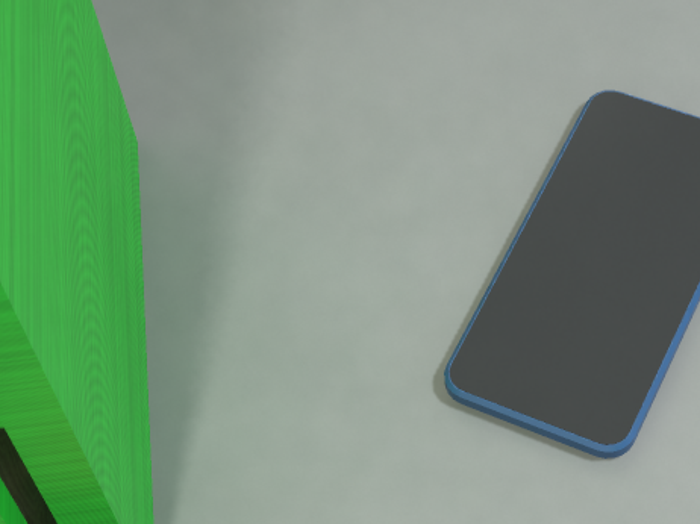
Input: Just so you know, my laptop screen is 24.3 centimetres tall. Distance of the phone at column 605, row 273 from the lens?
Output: It's 65.7 centimetres away.
